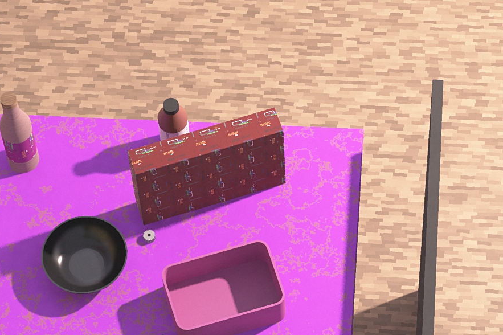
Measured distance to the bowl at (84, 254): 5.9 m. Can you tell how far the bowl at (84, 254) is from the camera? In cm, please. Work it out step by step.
Depth = 590.0 cm (as stated)
Answer: 590.0 cm
